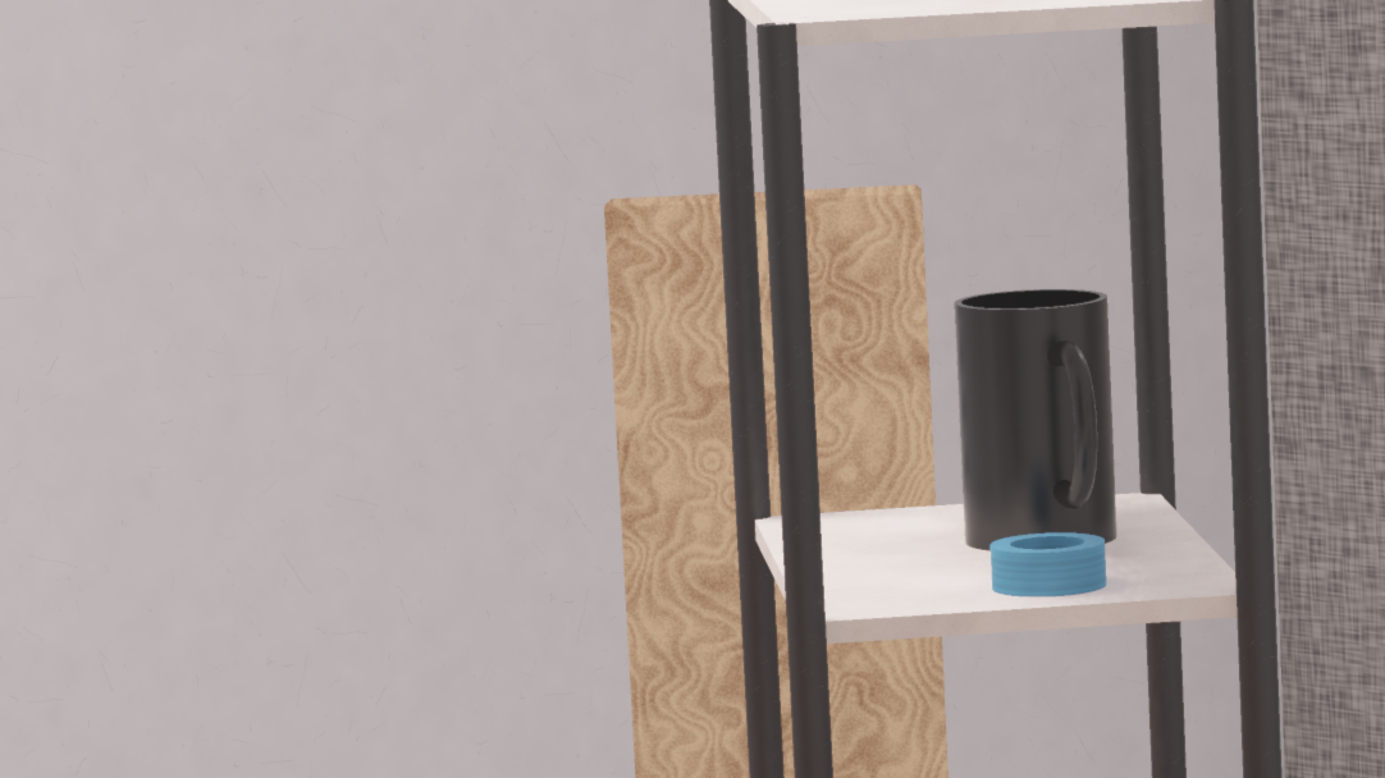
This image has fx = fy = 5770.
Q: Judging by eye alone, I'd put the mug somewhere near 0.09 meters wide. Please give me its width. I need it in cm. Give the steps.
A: Distance ≈ 254.5 cm
Edges: (960, 422), (1111, 415)
Size in the image = √((1111 − 960)² + (422 − 415)²) = 151 px
Physical size = distance × size in the image ÷ focal length = 254.5 × 151 ÷ 5770 = 6.7 cm
